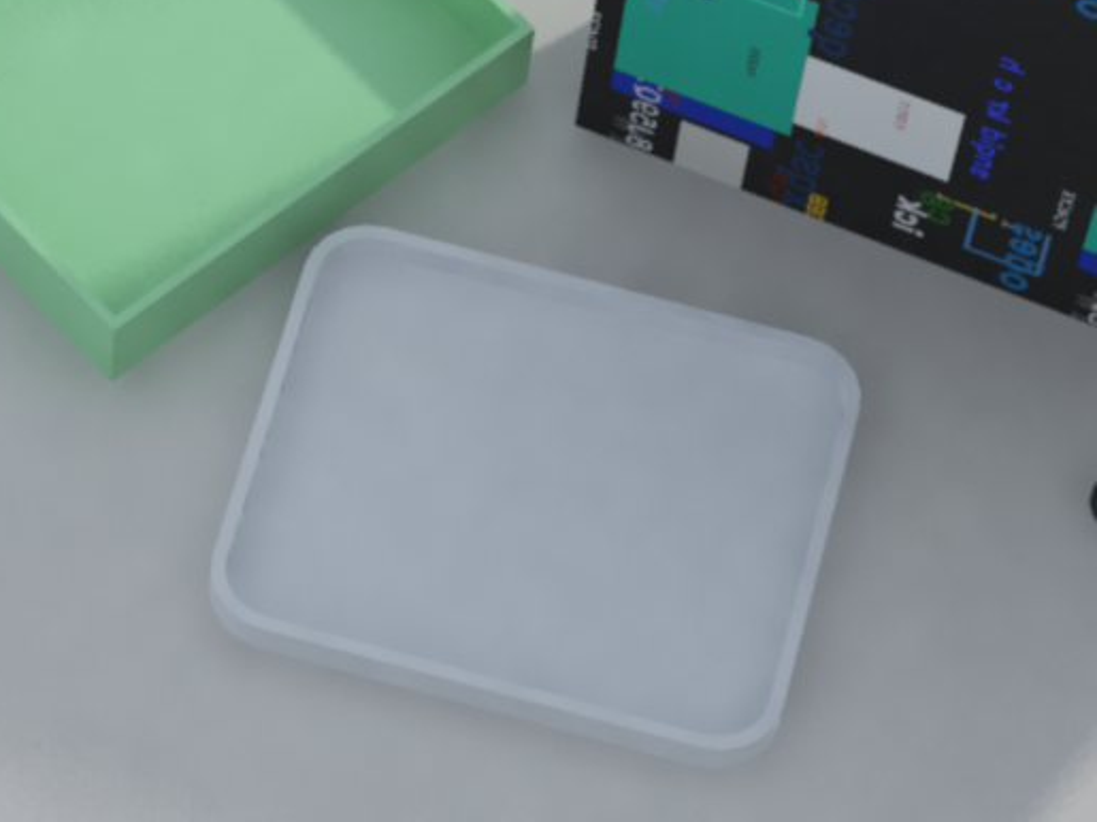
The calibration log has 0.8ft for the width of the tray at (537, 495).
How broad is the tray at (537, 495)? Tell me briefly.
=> Based on your figure, 0.8ft.
